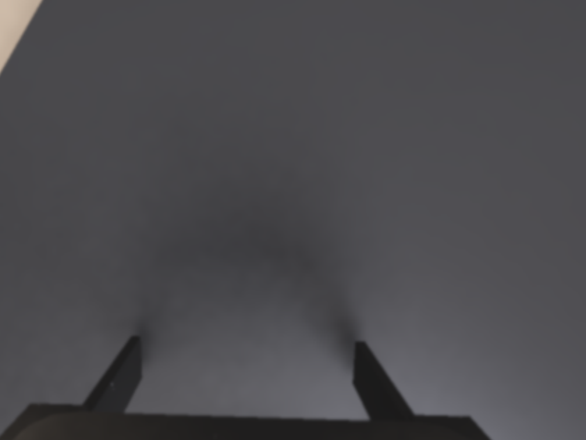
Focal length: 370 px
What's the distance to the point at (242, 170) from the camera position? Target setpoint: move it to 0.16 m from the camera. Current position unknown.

0.121 m

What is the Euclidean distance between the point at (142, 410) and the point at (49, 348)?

0.041 m

